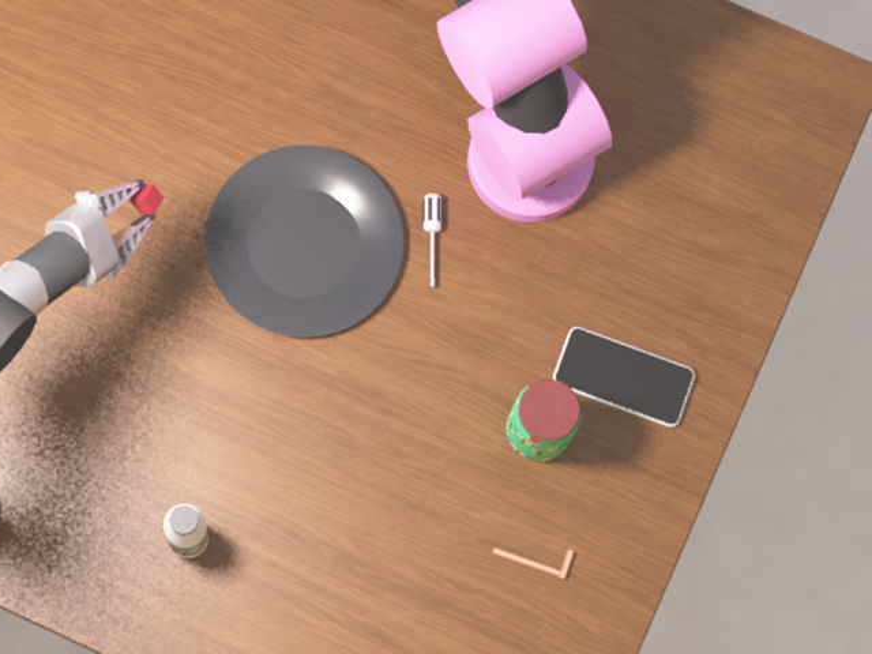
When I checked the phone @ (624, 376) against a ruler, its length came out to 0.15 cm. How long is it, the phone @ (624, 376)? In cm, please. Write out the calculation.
0.15 cm can't be right, so I'll go by the picture.
Depth ≈ 276.7 cm
Endpoints: (562, 354), (686, 400)
Apparent span = √((686 - 562)² + (400 - 354)²) = 132 px
Focal length ≈ 2490 px
Real span = depth × apparent span / focal length = 276.7 × 132 / 2490 = 14.7 cm
